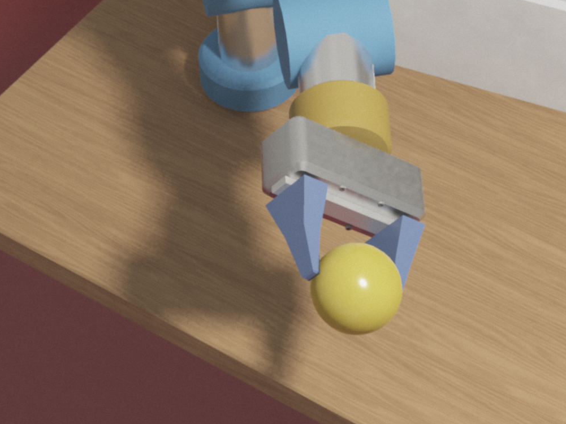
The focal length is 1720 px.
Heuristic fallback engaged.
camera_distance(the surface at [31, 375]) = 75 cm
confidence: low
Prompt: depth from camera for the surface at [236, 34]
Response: 153.2 cm

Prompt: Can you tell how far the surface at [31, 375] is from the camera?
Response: 249 cm

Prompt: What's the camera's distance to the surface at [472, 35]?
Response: 154.8 cm

